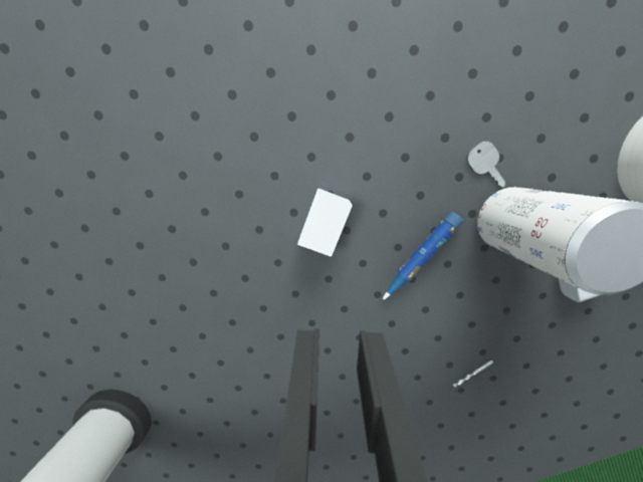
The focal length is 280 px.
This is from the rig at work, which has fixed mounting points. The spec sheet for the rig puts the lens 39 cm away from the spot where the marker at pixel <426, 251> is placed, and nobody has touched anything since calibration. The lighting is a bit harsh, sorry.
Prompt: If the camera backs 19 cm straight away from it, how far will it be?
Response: 58 cm.

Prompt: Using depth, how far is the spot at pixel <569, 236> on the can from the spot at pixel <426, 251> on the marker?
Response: 16 cm.

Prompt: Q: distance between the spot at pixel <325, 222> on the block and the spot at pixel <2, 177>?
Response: 45 cm.

